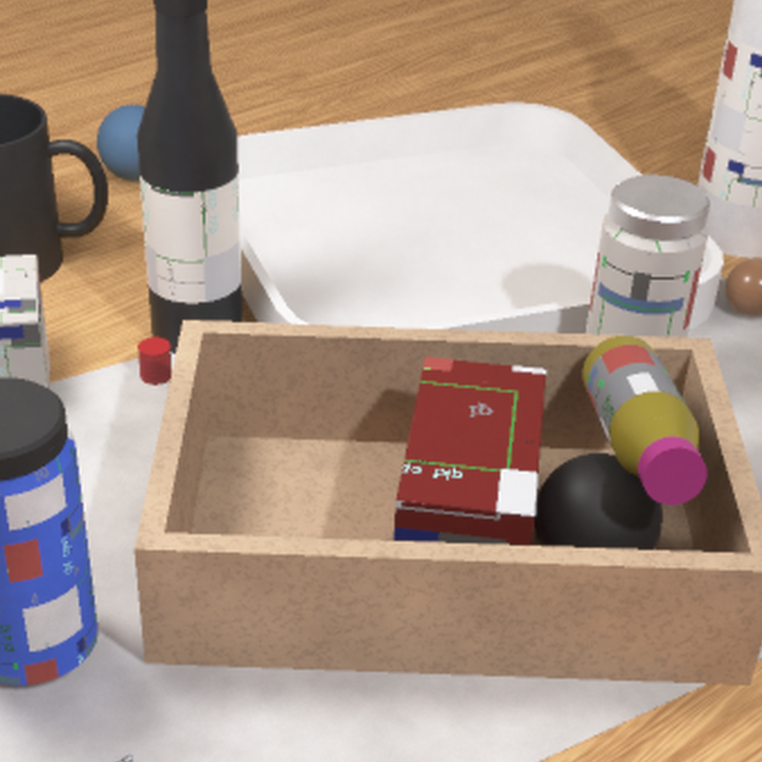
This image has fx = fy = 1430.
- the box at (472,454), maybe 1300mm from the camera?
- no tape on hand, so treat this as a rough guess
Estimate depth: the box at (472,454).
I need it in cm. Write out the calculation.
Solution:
Actual size ≈ 6.5 cm
Edge pixels: (407, 448), (537, 459)
Size in pixels = √((537 − 407)² + (459 − 448)²) = 130 px
Depth = focal length × actual size ÷ size in pixels = 1430 × 6.5 ÷ 130 = 71.5 cm
